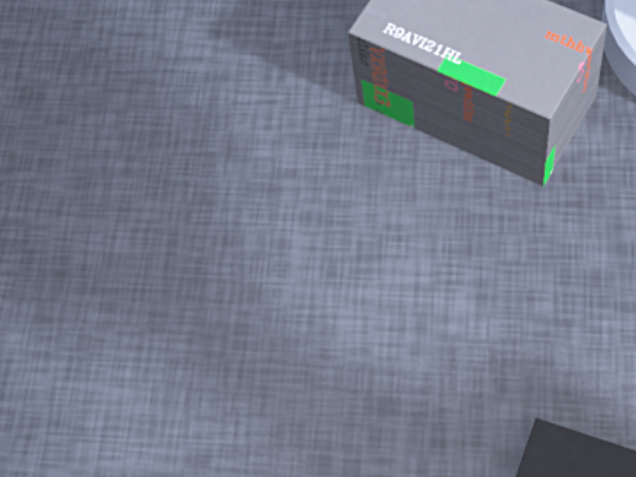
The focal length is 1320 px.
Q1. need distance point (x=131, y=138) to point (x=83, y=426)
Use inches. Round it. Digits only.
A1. 7

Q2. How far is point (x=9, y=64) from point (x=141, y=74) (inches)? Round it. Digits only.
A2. 3

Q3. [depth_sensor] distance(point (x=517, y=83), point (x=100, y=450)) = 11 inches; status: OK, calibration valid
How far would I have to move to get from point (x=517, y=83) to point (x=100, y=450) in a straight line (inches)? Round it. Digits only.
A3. 11

